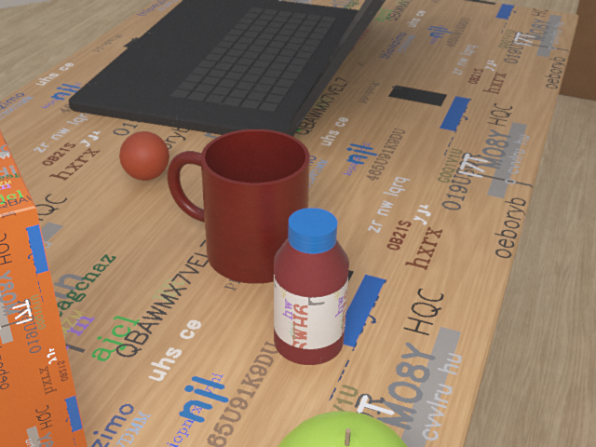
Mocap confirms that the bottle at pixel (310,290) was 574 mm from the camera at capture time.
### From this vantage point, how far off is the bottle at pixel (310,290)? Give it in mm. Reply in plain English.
That's given as 574 mm.

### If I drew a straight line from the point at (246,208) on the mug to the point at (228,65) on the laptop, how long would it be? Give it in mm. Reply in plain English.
It comes to 429 mm.

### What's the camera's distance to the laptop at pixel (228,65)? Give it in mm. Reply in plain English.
1031 mm.

